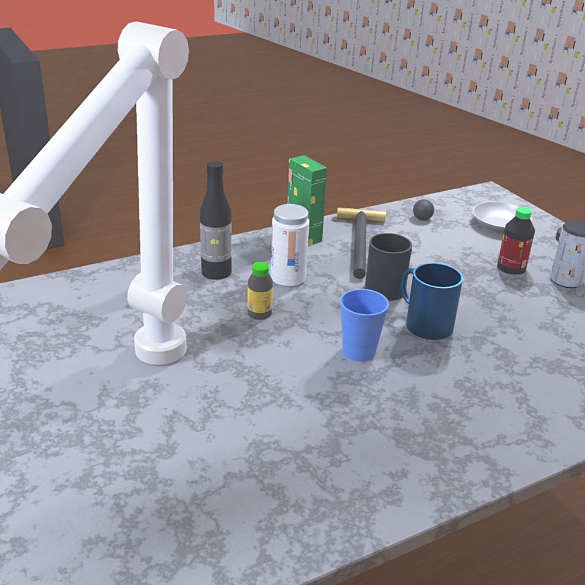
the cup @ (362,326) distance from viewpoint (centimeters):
124
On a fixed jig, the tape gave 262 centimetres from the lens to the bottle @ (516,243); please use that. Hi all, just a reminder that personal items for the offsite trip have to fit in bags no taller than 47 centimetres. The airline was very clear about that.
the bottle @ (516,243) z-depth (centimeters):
262
